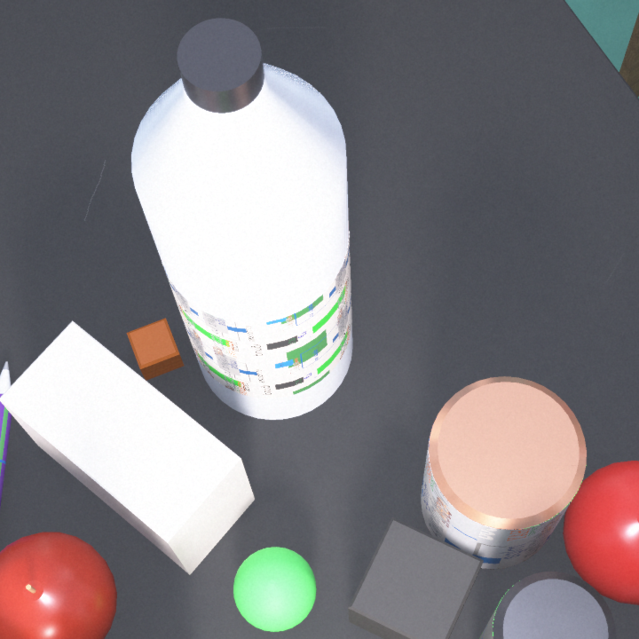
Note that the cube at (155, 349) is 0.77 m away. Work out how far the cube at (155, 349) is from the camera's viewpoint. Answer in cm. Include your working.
Distance ≈ 77.0 cm, as given
So the depth is 77.0 cm.
